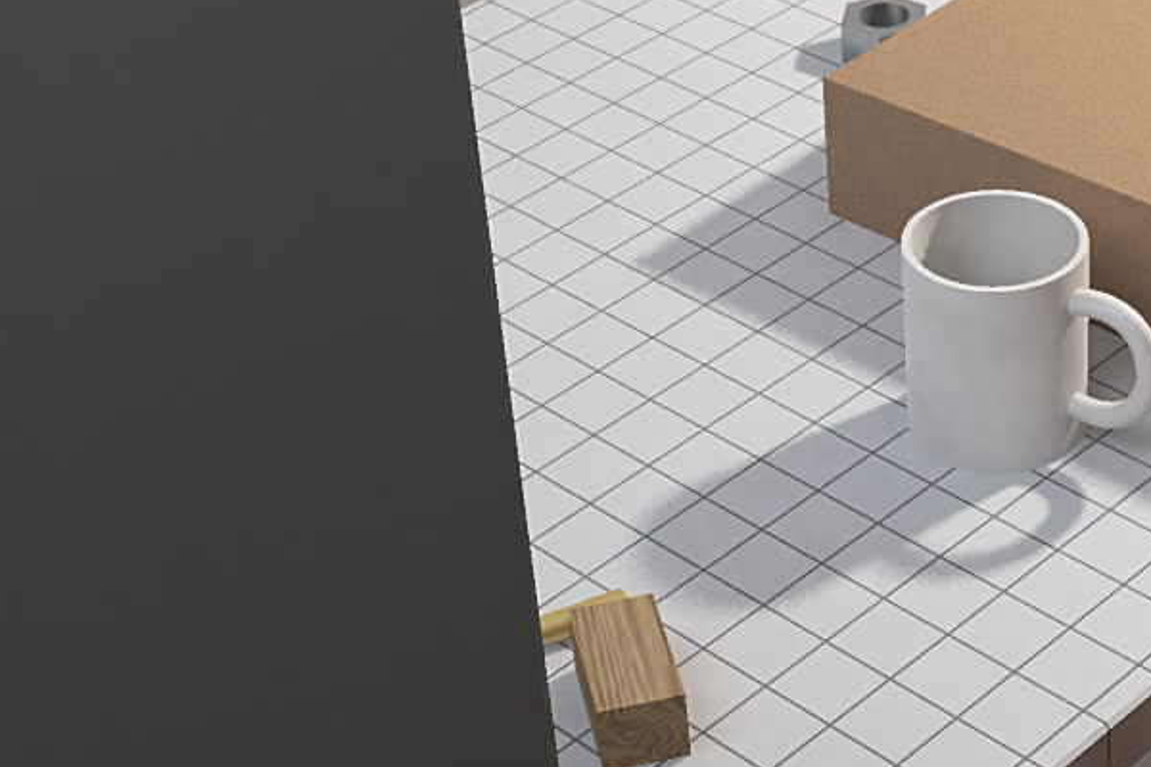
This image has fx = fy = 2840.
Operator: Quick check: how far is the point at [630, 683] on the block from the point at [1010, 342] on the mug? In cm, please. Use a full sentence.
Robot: Measured point to point, the point at [630, 683] on the block and the point at [1010, 342] on the mug are 19.8 centimetres apart.
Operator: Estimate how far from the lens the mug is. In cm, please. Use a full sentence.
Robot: The mug is at a depth of 104.3 centimetres.
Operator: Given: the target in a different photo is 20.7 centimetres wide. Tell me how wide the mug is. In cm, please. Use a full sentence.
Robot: The mug has a width of 9 centimetres.
